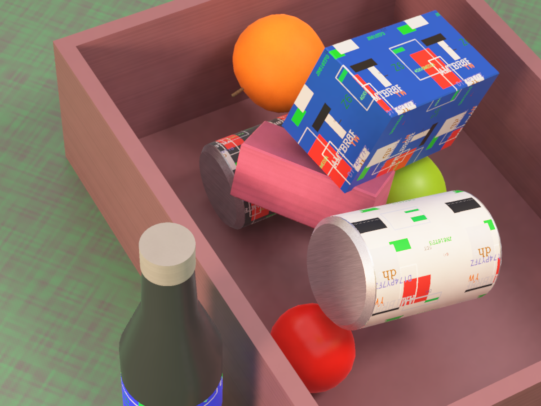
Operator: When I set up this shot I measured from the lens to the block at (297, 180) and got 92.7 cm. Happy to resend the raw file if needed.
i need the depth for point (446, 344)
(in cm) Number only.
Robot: 96.4
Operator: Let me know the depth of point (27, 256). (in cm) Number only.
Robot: 100.6
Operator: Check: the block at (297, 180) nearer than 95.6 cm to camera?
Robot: yes
